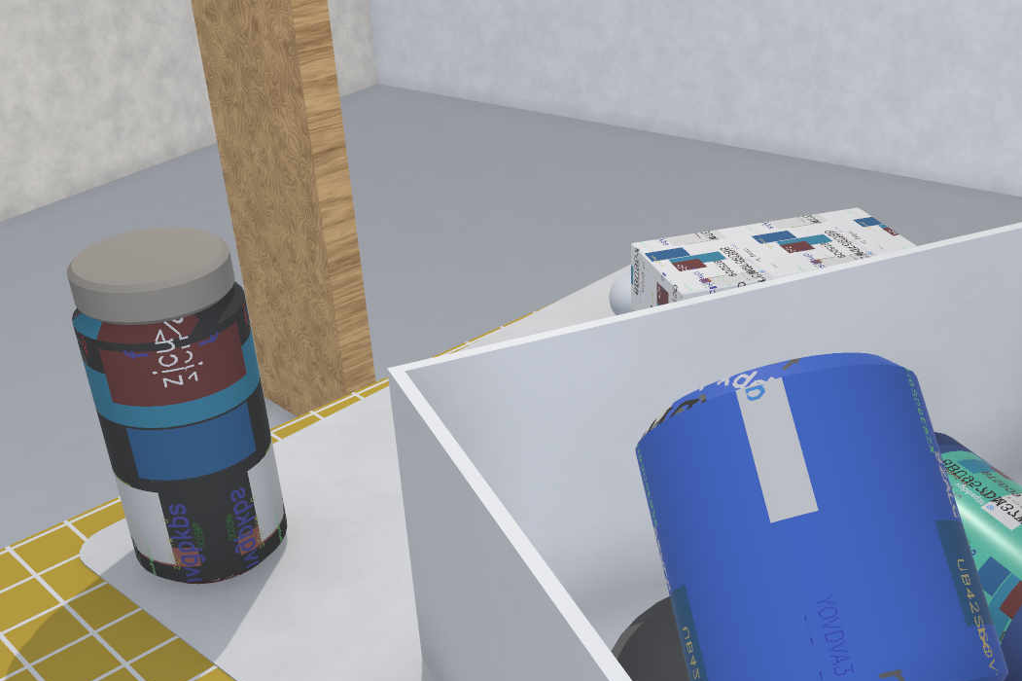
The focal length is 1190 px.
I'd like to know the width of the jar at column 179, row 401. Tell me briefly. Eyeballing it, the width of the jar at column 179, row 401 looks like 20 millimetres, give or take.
Close to 59 millimetres.
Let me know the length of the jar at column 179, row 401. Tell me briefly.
It's about 137 millimetres long.
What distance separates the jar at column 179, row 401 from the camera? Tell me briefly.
It's roughly 425 millimetres from the lens.
